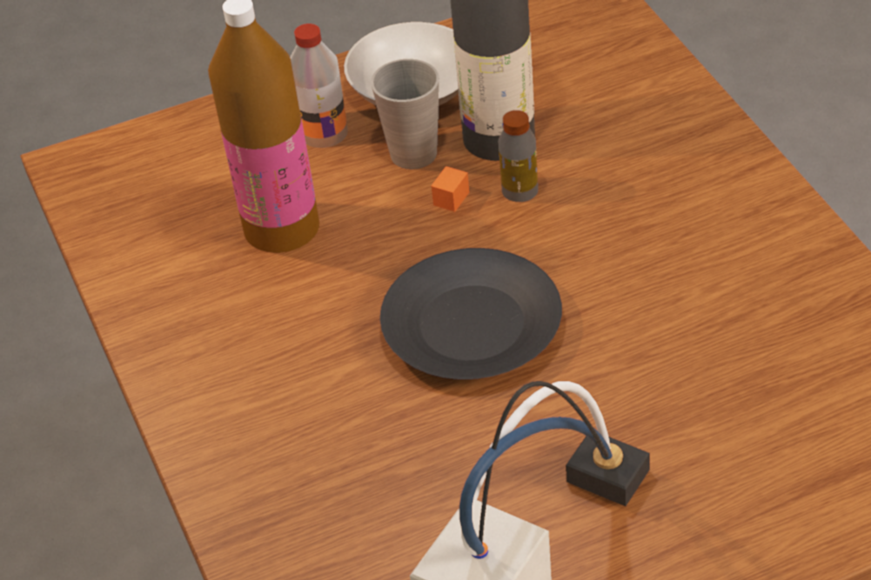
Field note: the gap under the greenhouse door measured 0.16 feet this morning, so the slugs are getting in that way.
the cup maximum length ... 0.4 feet
